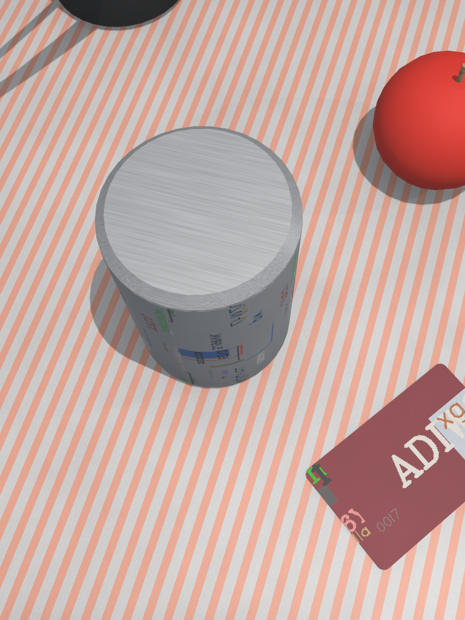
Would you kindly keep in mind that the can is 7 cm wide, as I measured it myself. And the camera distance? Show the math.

Actual size = 7.0 cm (as stated)
Endpoints: (122, 296), (302, 208)
Size in the image = √((302 - 122)² + (296 - 208)²) = 200 px
Focal length ≈ 690 px
Distance = focal length · actual size / size in the image = 690 · 7.0 / 200 = 24.1 cm
